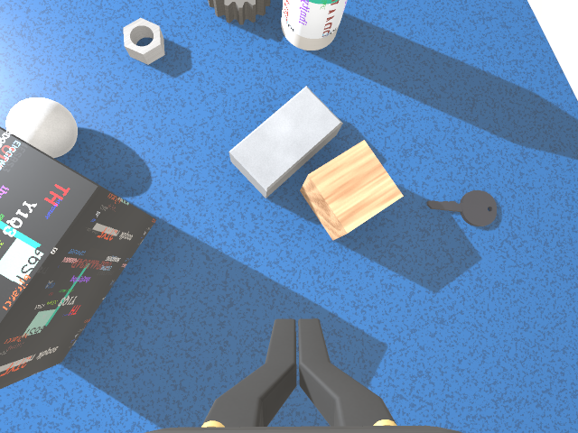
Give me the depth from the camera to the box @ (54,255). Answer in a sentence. The depth of the box @ (54,255) is 16.4 centimetres.
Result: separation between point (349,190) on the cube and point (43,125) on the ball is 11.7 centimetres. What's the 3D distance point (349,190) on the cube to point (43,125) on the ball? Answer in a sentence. Measured point to point, point (349,190) on the cube and point (43,125) on the ball are 11.7 centimetres apart.
